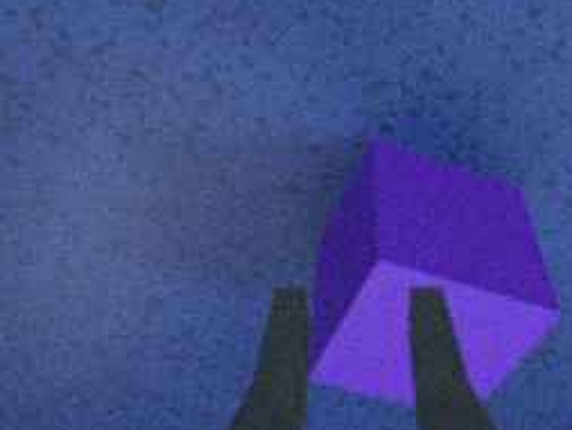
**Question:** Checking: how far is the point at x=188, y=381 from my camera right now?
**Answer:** 0.266 m

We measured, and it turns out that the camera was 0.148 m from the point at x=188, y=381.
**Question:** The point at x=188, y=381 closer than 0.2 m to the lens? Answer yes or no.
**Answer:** Yes

